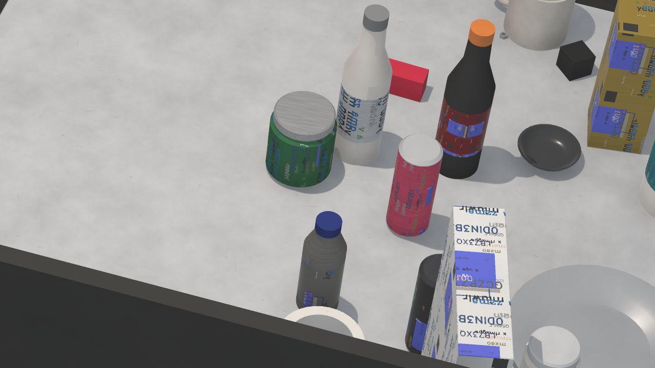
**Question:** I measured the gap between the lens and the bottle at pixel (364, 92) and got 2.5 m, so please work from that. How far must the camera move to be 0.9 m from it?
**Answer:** 1.6 m.

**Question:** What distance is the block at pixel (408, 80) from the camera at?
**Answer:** About 2.66 m.

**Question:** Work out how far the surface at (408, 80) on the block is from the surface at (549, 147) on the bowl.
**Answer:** About 0.2 m.

